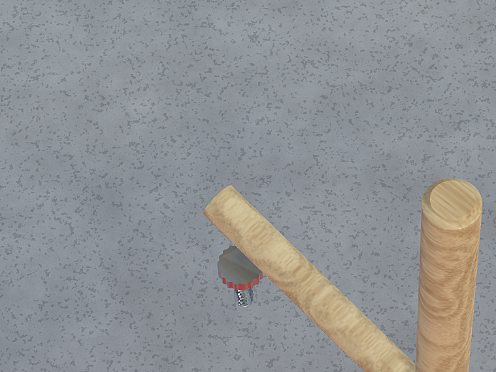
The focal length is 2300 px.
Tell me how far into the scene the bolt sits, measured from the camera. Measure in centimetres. ~70.1 cm.
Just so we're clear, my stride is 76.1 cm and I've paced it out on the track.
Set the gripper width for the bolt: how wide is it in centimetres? ~1.4 cm.
